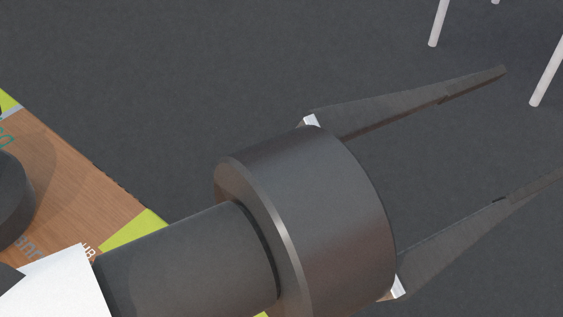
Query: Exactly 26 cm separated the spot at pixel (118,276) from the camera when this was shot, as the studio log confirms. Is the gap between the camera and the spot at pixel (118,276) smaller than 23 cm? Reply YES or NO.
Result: NO
